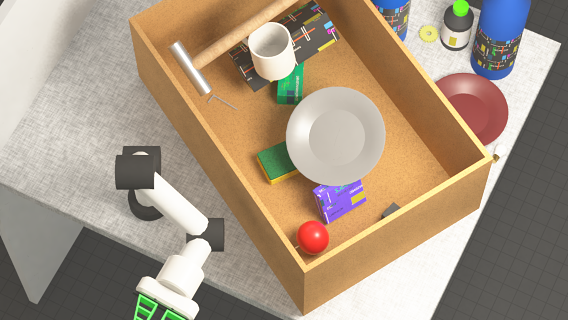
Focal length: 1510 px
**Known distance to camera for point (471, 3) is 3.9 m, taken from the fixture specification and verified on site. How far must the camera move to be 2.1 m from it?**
1.8 m

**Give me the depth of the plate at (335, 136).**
approx. 2.86 m

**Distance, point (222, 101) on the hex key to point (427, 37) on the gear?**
approx. 0.43 m

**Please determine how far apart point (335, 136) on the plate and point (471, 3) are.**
approx. 1.17 m

